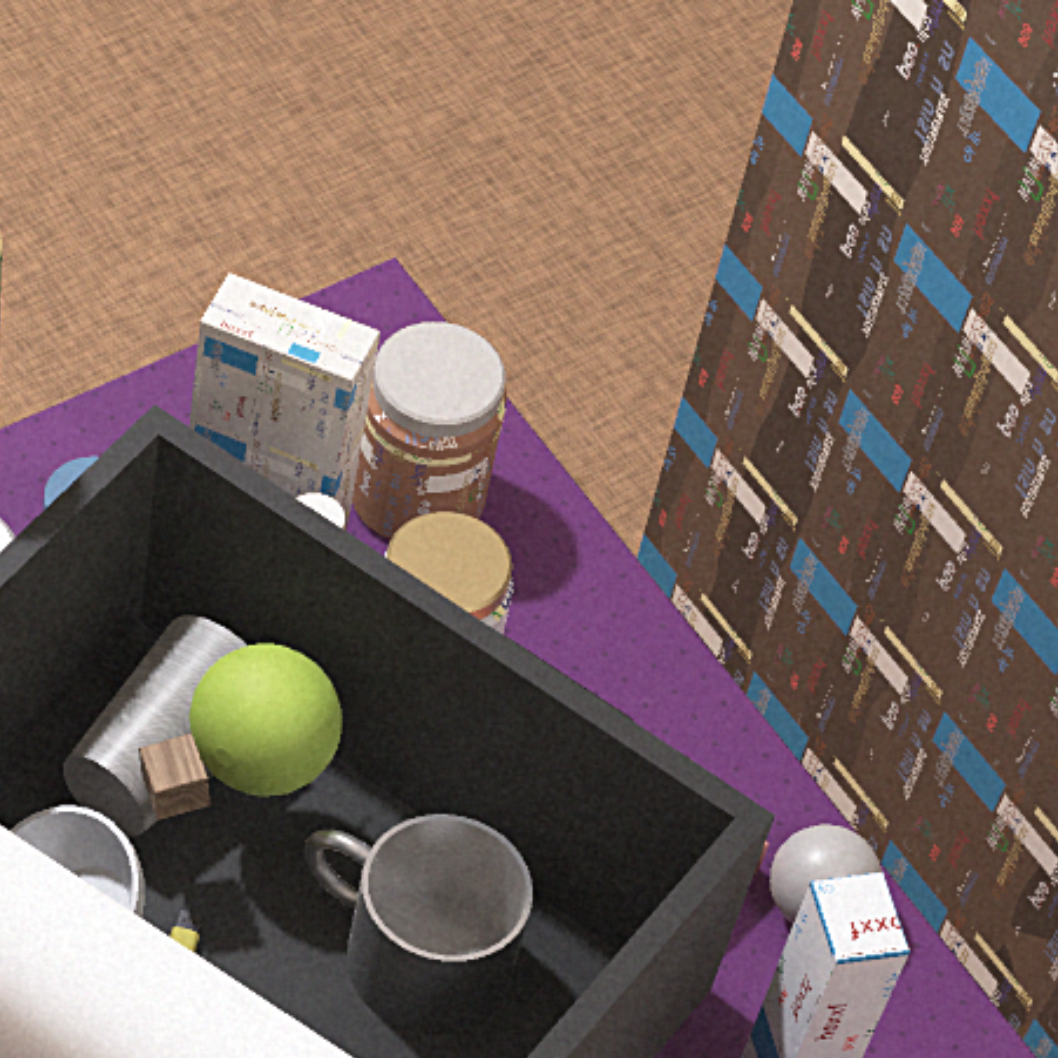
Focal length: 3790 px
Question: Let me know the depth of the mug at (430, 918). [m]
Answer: 1.97 m

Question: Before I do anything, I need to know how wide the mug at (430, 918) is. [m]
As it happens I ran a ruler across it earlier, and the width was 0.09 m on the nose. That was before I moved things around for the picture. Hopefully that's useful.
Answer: 0.09 m

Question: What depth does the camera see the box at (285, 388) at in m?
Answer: 1.84 m

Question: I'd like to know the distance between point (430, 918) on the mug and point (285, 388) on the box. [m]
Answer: 0.27 m

